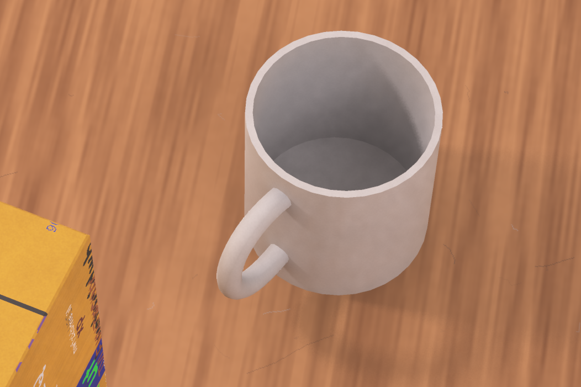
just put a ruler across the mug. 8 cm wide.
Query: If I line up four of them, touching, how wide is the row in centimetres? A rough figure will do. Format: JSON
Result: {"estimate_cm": 32}
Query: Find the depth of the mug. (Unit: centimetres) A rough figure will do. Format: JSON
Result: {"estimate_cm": 102}
